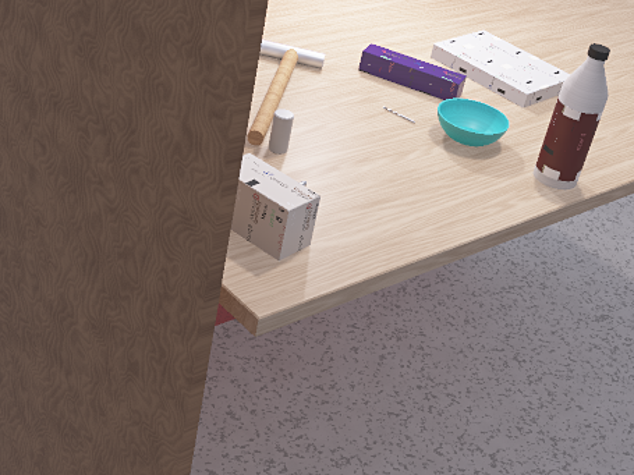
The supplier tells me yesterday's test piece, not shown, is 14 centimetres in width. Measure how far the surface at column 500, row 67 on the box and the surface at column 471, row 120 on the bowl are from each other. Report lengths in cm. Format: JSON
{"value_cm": 21}
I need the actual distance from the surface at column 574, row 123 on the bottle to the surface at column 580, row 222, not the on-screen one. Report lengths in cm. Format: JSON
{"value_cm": 188}
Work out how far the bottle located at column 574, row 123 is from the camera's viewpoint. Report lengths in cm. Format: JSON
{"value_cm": 162}
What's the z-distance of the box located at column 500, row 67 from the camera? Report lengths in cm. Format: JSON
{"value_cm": 196}
